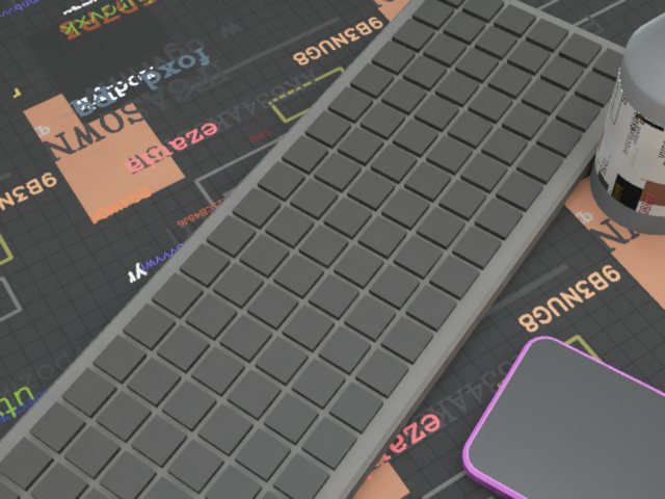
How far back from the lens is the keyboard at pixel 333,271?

18.8 inches

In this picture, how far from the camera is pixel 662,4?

23 inches

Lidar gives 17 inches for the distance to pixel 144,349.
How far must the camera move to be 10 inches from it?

7 inches

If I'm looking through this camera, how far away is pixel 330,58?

21.1 inches

